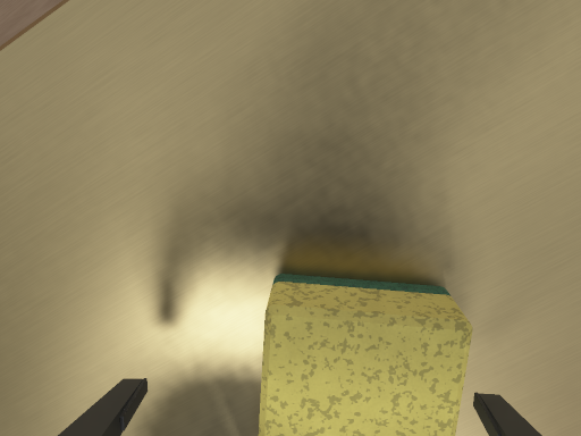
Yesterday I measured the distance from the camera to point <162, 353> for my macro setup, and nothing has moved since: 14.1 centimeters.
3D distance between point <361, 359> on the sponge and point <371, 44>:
7.7 centimeters
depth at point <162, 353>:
14.1 centimeters
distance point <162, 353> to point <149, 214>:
4.3 centimeters
